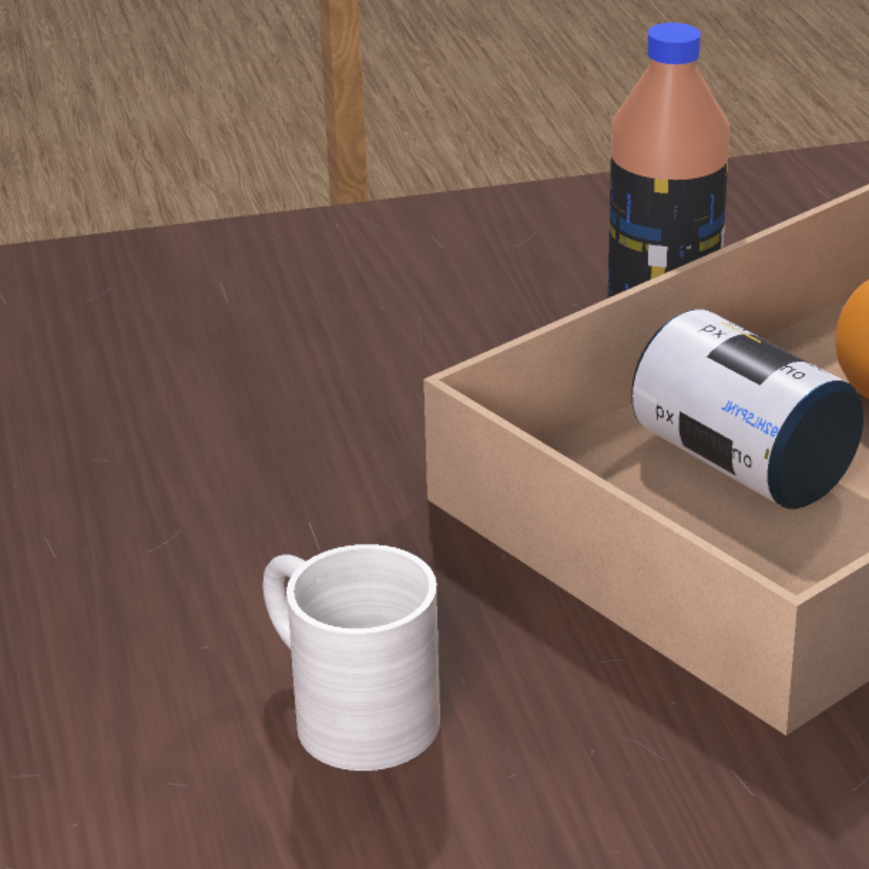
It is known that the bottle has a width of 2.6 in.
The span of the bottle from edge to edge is 2.6 in.
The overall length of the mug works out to 3.9 in.
